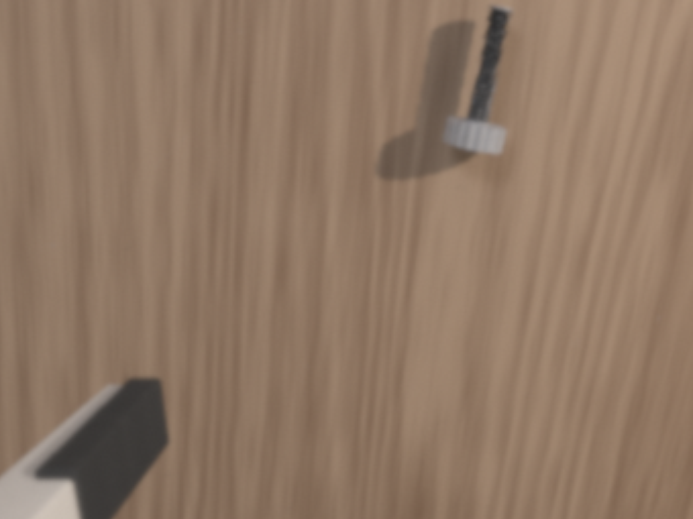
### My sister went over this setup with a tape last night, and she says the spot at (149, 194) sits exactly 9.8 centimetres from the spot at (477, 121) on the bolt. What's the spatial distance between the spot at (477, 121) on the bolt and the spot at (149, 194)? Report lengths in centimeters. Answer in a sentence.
I get 9.8 centimetres.

